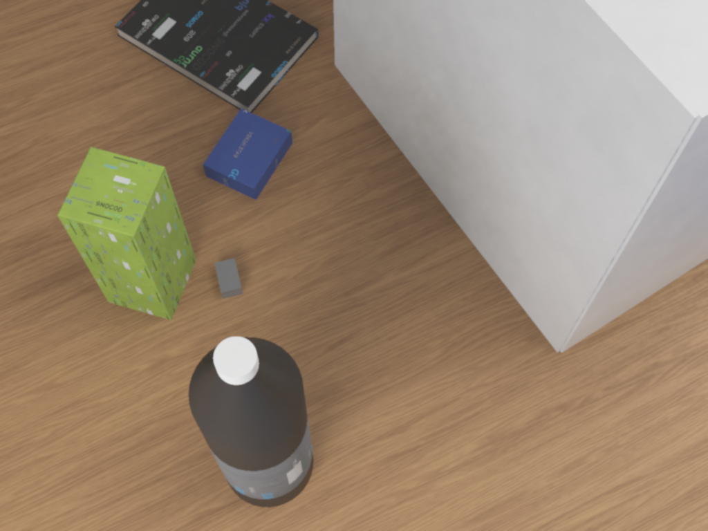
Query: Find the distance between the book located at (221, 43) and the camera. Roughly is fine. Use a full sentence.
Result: The book located at (221, 43) has a depth from the camera of 114 centimeters.
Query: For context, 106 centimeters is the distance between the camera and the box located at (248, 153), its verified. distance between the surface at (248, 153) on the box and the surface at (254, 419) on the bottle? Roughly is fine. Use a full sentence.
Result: Measured point to point, the surface at (248, 153) on the box and the surface at (254, 419) on the bottle are 43 centimeters apart.
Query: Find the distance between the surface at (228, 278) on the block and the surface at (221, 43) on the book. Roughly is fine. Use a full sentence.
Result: The segment joining the surface at (228, 278) on the block and the surface at (221, 43) on the book has a length of 30 centimeters.
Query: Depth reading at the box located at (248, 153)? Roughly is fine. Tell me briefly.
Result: The depth of the box located at (248, 153) is 106 centimeters.
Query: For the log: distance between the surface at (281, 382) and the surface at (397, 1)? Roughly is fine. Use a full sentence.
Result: The direct distance between the surface at (281, 382) and the surface at (397, 1) works out to 39 centimeters.
